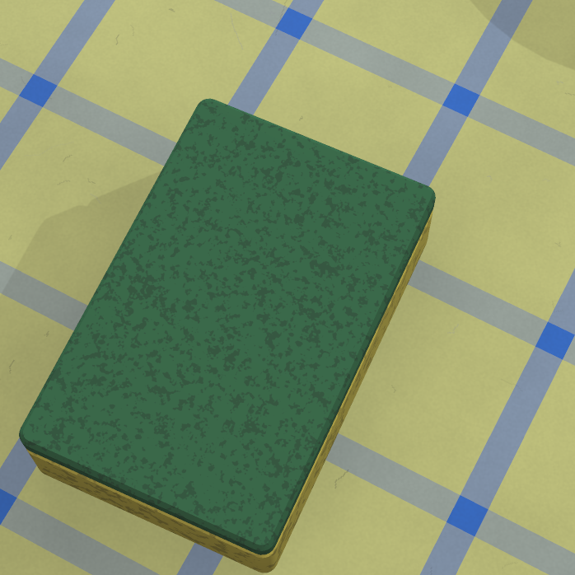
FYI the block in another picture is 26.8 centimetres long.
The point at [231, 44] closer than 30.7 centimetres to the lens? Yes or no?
no
